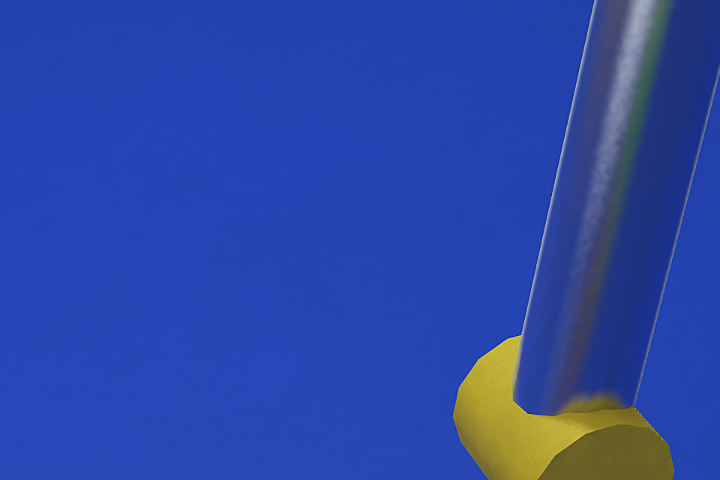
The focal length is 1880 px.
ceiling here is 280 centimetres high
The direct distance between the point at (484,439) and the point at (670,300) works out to 33.5 centimetres.
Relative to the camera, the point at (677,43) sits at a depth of 58.4 centimetres.
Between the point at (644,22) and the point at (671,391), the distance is 36.6 centimetres.
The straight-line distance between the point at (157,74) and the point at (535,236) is 32.1 centimetres.
